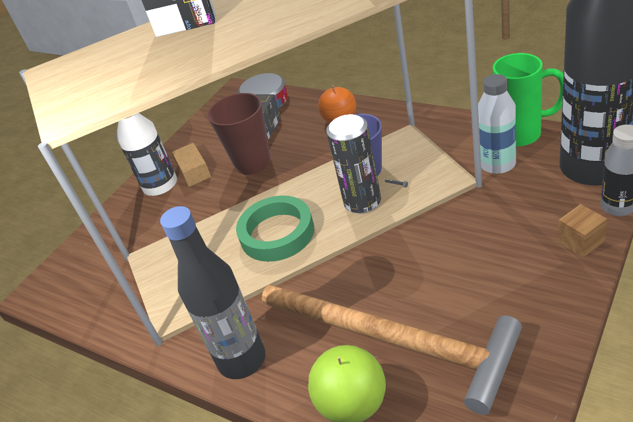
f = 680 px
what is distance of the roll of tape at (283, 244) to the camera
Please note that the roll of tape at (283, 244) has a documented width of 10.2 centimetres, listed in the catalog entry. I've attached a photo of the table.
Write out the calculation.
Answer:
Real size ≈ 10.2 cm, as given
Opposite edges: (240, 242), (311, 214)
Size in the image = √((311 - 240)² + (242 - 214)²) = 76 px
Depth = focal length × real size / size in the image = 680 × 10.2 / 76 = 91.3 cm
